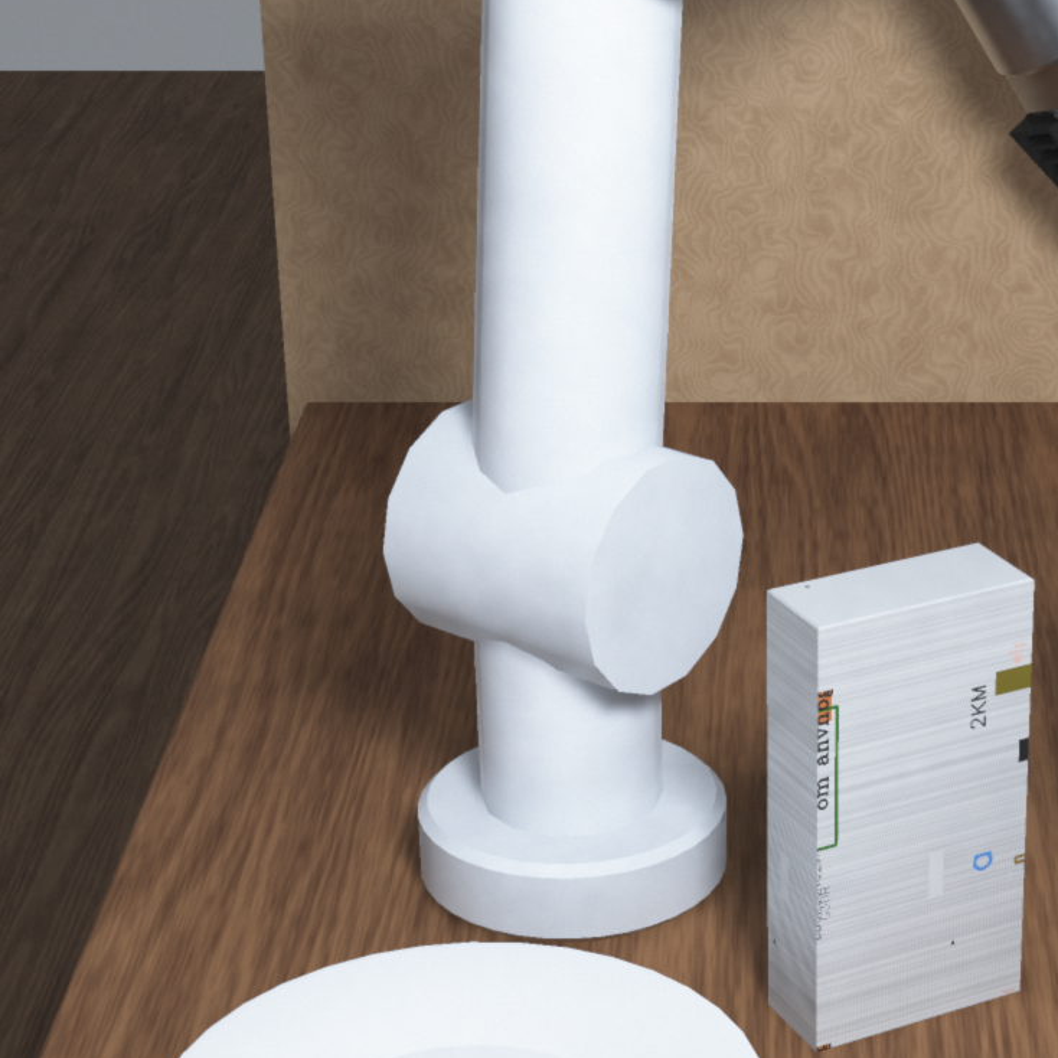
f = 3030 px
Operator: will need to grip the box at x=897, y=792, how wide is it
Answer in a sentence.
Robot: The physical width of the box at x=897, y=792 comes out to 9.7 cm.
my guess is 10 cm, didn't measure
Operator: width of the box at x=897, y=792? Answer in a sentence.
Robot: The box at x=897, y=792 has a width of 9.7 cm.
